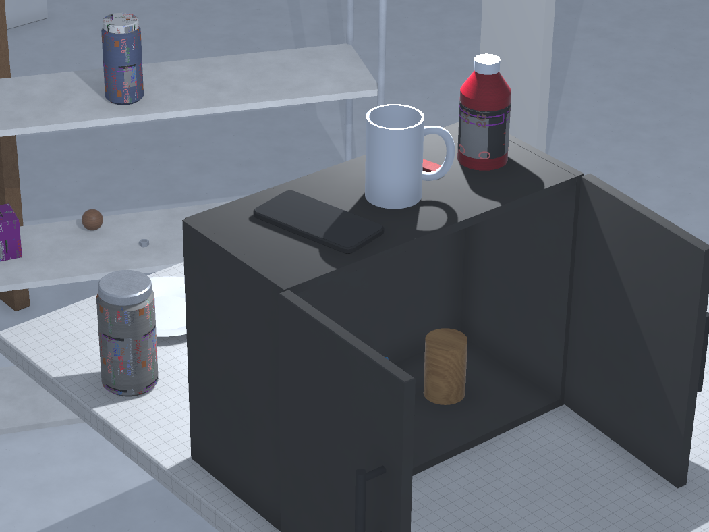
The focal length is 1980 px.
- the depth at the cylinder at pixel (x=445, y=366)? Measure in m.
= 2.4
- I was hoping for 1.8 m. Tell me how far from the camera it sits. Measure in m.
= 2.4
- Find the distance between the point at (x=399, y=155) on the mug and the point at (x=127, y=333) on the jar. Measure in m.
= 0.5
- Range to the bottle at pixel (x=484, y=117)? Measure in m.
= 2.3
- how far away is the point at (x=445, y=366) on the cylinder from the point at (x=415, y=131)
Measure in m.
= 0.4
